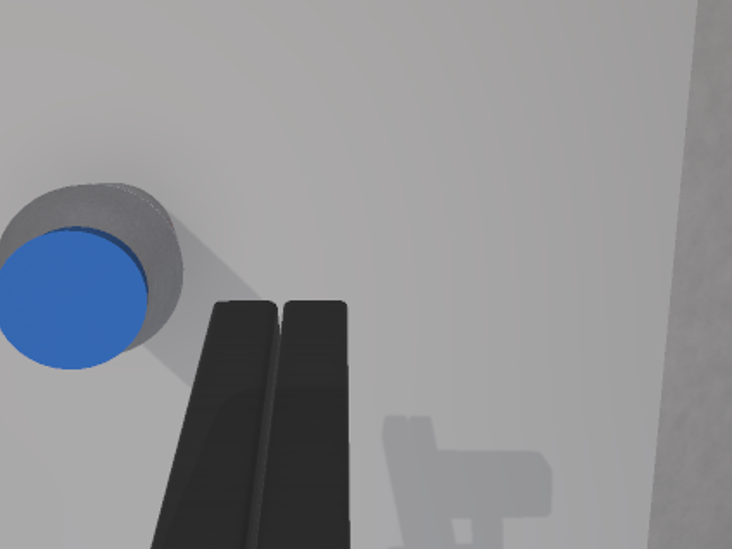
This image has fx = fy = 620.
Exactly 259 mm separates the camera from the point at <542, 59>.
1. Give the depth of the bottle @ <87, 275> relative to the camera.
109 mm
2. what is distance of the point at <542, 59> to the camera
259 mm
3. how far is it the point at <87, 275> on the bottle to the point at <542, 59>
213 mm
